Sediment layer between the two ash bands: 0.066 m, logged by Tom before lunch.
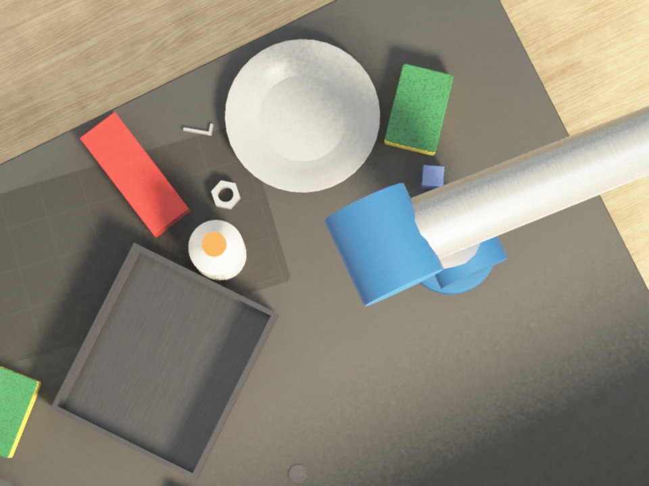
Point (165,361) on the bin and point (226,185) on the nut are 0.24 m apart.
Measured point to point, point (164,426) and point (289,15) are 1.09 m apart.
